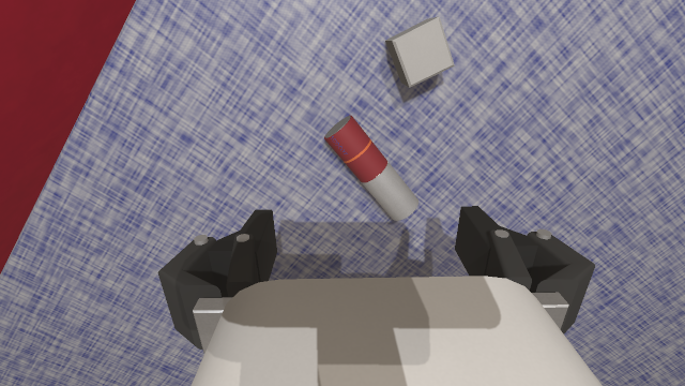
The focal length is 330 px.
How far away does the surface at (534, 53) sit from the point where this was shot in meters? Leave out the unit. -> 0.191
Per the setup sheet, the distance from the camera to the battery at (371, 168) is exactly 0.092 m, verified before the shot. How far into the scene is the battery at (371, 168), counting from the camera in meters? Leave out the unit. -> 0.092
